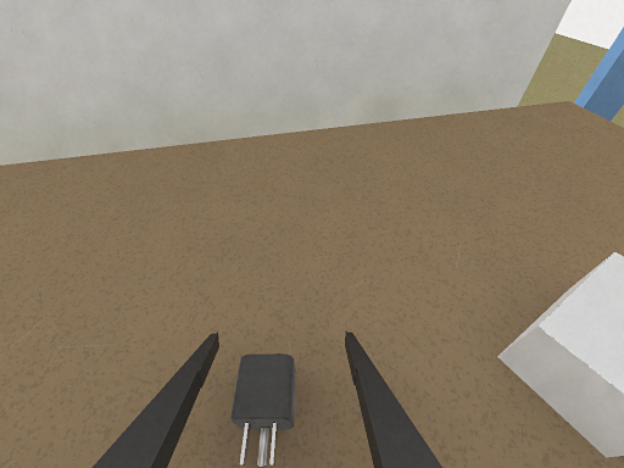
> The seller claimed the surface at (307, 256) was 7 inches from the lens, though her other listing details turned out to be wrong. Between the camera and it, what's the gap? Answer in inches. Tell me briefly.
Maybe 9 inches.
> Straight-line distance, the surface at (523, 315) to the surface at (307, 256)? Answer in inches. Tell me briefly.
Close to 6 inches.
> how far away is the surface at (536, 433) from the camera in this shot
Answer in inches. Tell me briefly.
Approximately 6 inches.
